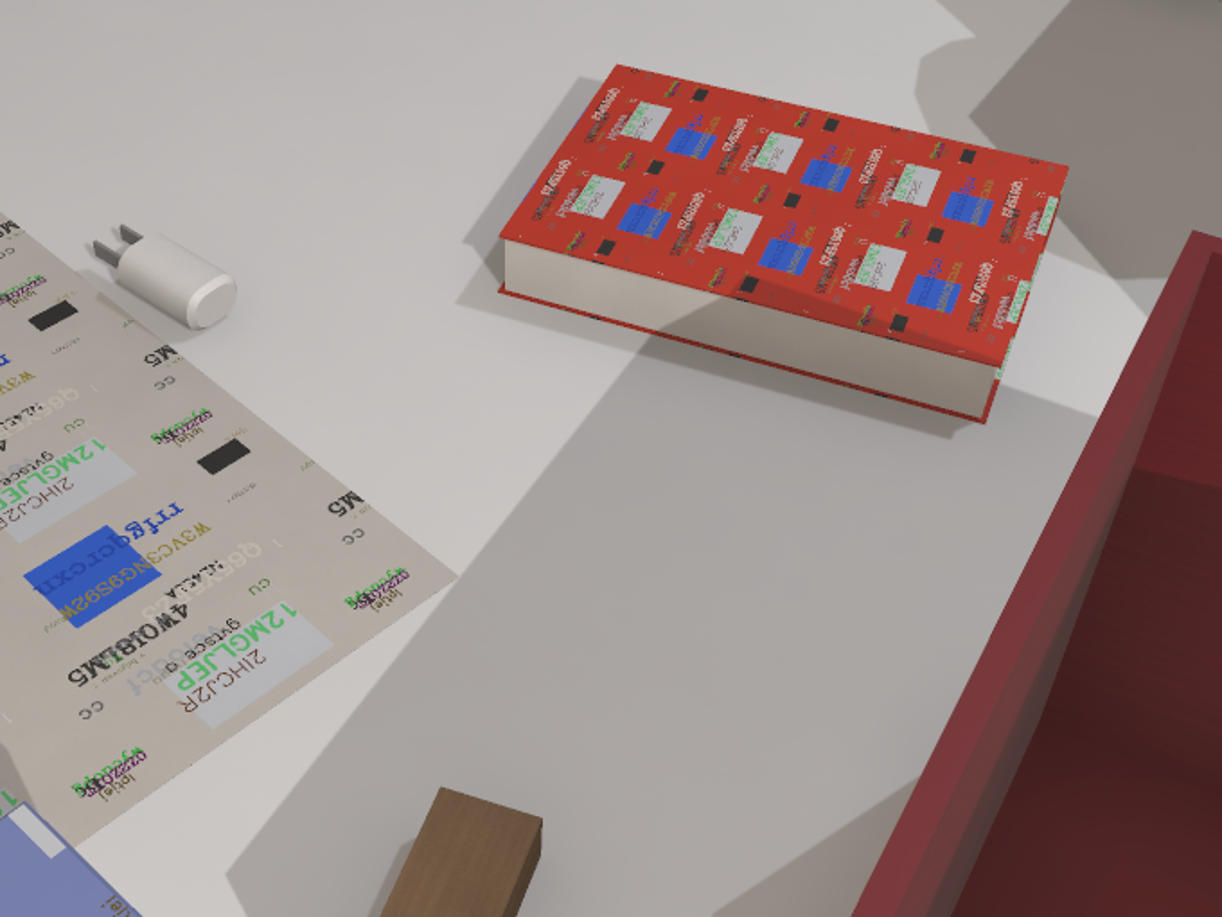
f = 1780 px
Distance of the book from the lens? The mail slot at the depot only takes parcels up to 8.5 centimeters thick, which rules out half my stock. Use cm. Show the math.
Physical span ≈ 17.7 cm
Endpoints: (547, 165), (1028, 295)
Apparent span = √((1028 − 547)² + (295 − 165)²) = 498 px
Depth = focal length × physical span / apparent span = 1780 × 17.7 / 498 = 63.3 cm
